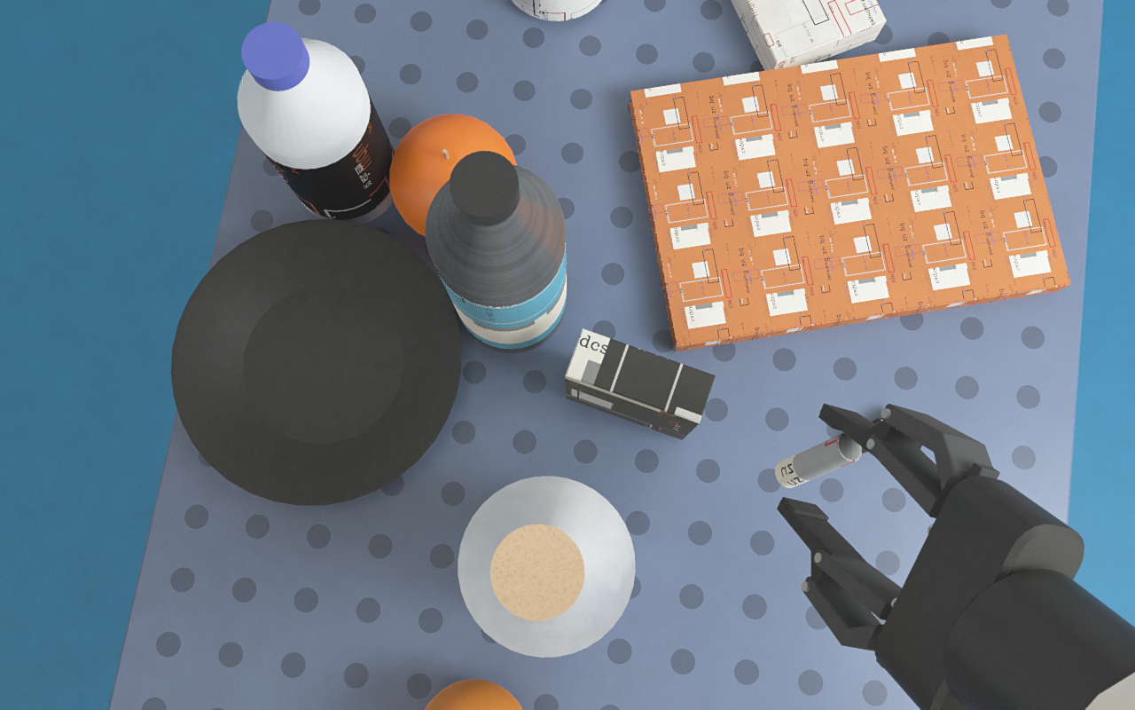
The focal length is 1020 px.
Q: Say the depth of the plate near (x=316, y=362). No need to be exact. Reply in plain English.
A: Relative to the camera, the plate near (x=316, y=362) sits at a depth of 64 cm.
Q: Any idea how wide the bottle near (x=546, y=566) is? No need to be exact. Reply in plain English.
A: In reality, the bottle near (x=546, y=566) is 7 cm wide.
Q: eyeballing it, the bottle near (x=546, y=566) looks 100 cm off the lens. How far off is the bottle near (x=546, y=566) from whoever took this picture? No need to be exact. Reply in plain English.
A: The bottle near (x=546, y=566) has a depth from the camera of 32 cm.
